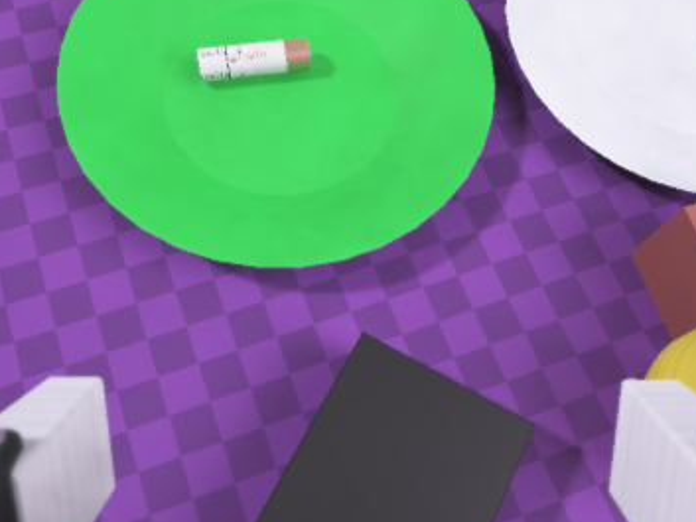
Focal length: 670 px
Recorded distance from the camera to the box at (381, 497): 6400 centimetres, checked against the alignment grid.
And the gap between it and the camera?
Roughly 22.3 centimetres. The 6400 centimetres figure must have the wrong number or unit.
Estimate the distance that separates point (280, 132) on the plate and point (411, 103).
6.2 centimetres.
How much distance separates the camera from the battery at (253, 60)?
30.4 centimetres.
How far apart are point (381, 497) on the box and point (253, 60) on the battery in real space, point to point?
19.6 centimetres.
